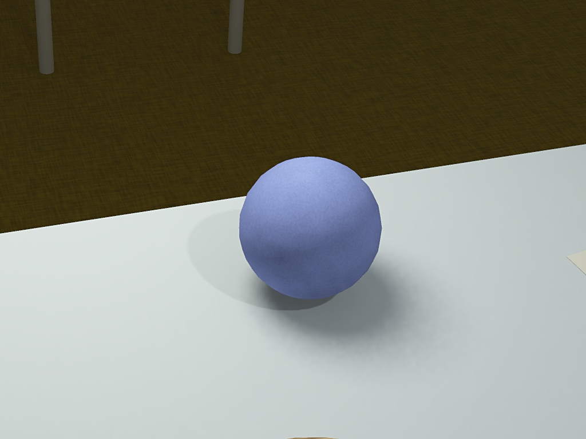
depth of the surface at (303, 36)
approximately 2.42 meters
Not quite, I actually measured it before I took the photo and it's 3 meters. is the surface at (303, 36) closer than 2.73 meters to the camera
no
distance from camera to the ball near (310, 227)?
approximately 0.54 meters
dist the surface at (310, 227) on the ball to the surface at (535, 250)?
approximately 0.15 meters
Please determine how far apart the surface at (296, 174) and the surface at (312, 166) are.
approximately 0.01 meters
